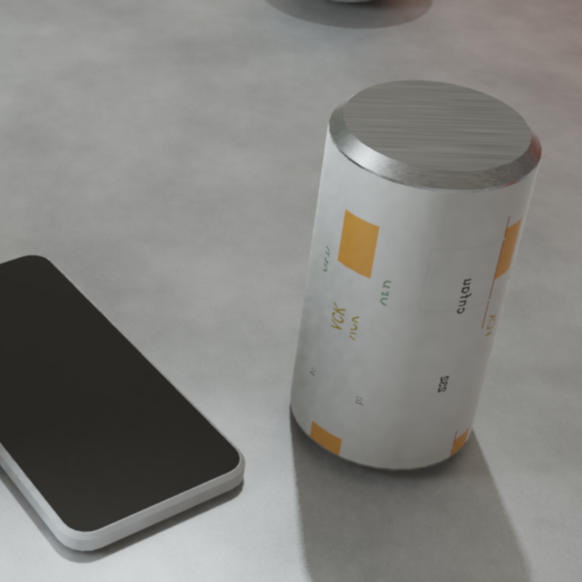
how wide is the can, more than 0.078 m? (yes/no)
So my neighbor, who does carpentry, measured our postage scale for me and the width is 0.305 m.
no
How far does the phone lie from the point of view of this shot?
roughly 0.469 m
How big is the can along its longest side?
roughly 0.132 m
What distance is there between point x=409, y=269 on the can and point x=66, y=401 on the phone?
roughly 0.135 m
